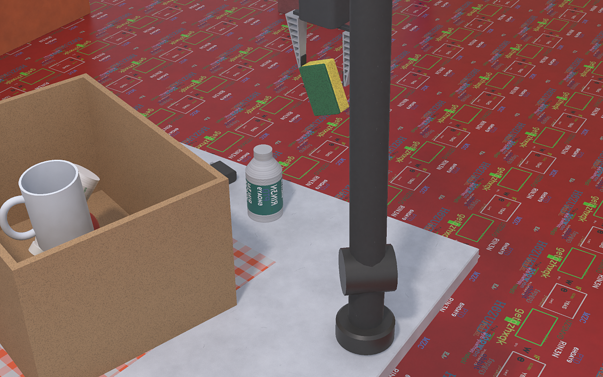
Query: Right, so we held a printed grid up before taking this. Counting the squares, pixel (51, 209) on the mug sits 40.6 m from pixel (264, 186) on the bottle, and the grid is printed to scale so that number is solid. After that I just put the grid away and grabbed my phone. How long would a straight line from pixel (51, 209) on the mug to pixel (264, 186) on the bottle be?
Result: It looks closer to 40.6 cm, so I'd double-check that 40.6 m.
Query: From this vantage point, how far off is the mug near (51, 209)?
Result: Approximately 110.2 cm
